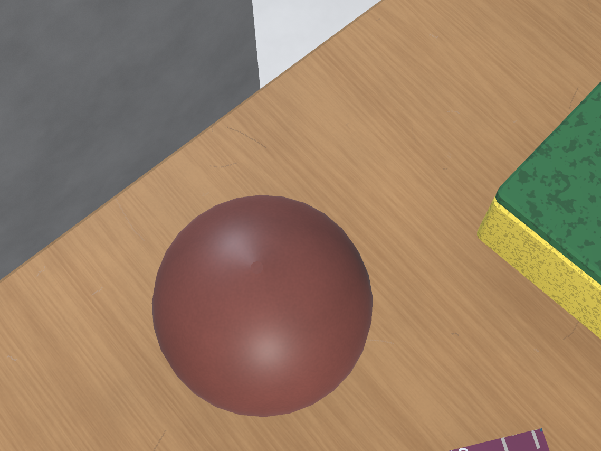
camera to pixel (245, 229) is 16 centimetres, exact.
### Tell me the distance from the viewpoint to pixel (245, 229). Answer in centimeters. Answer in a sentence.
The range from the camera to pixel (245, 229) is 16cm.

